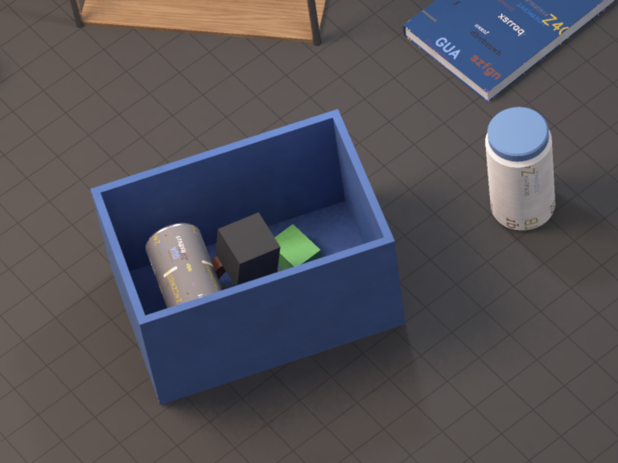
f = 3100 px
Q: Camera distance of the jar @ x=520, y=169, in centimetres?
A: about 356 cm
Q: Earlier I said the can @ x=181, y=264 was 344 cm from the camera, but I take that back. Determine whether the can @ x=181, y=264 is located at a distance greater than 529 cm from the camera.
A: nope
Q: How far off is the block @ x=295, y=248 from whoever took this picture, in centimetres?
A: about 363 cm
